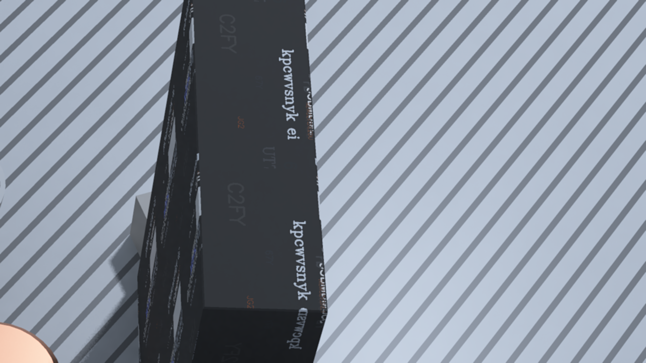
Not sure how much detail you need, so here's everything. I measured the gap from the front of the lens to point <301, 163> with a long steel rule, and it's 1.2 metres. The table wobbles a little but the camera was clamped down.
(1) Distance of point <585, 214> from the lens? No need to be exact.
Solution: approx. 1.6 metres
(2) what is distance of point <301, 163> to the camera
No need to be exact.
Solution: 1.2 metres
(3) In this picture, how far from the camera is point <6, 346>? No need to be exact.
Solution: approx. 1.4 metres
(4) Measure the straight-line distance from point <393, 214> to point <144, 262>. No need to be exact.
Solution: approx. 0.2 metres
